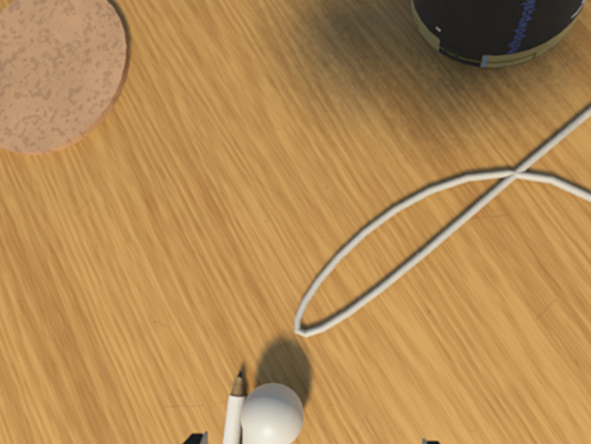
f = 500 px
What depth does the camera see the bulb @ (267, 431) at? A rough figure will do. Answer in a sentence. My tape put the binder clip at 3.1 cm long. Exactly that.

The depth is 19 cm.

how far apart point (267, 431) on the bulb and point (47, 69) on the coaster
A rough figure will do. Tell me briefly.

Estimated: 22 cm.

